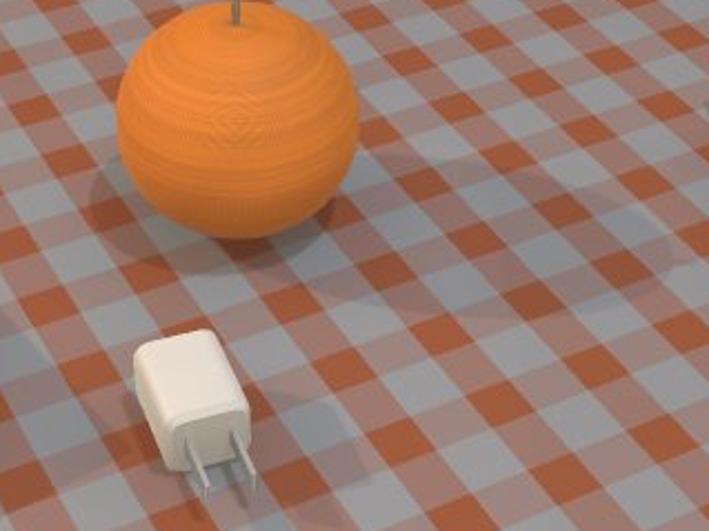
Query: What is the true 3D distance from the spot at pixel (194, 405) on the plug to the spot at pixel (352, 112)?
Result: 116 mm
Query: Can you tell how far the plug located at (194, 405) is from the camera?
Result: 492 mm
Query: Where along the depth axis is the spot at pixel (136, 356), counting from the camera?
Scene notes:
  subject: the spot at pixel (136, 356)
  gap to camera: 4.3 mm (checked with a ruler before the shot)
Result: Roughly 510 mm. The 4.3 mm figure must have the wrong number or unit.
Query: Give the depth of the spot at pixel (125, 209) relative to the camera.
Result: 592 mm
